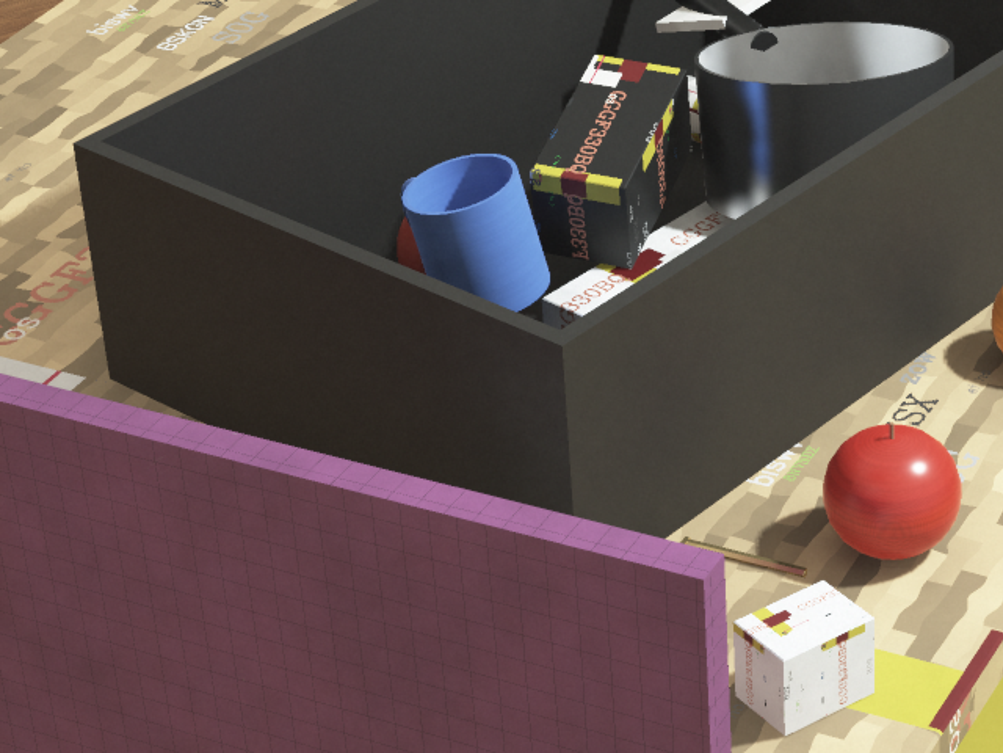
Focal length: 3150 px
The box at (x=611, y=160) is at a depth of 2 m.
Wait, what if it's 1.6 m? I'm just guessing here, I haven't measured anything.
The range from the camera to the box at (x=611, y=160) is 2 m.
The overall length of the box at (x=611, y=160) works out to 0.14 m.
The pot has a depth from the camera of 1.99 m.
